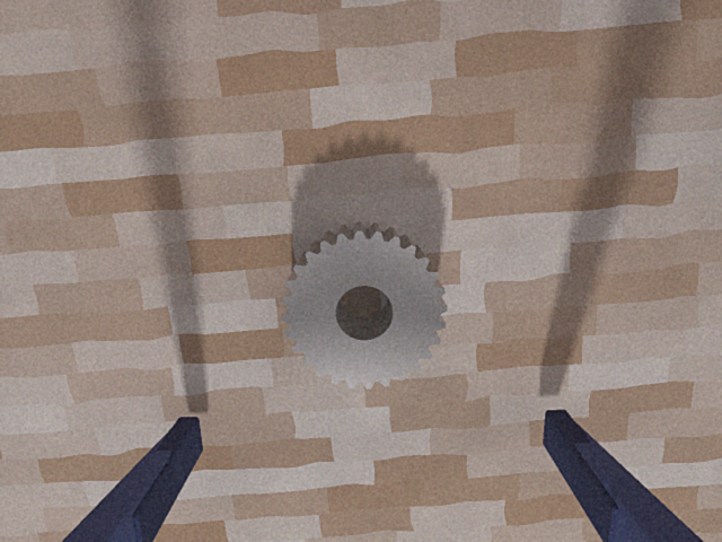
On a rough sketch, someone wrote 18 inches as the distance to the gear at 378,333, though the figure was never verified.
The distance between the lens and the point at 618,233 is 5.1 inches.
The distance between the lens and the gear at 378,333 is 4.7 inches.
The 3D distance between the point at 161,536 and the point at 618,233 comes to 6.9 inches.
